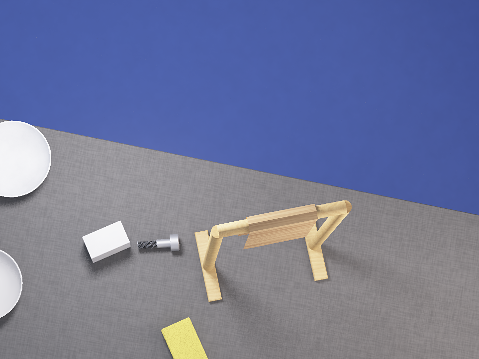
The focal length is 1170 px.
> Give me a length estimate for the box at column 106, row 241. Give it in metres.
0.09 meters.
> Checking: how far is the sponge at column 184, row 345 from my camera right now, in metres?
2.59 meters.
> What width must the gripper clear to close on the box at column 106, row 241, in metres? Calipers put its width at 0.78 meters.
It looks closer to 0.06 meters, so I'd double-check that 0.78 meters.
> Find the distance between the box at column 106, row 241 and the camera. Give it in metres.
2.6 meters.
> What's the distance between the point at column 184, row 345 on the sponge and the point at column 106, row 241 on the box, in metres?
0.29 meters.
